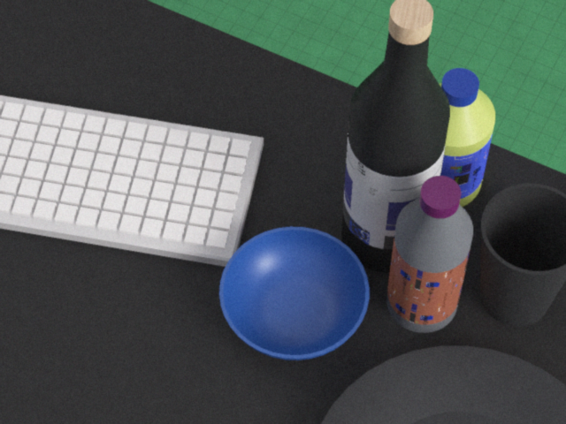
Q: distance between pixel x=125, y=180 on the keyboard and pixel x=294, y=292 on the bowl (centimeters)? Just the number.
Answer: 18
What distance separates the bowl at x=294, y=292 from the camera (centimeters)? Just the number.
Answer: 124
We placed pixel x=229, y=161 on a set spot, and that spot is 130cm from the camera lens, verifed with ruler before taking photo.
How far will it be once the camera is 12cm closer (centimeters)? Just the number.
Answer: 118
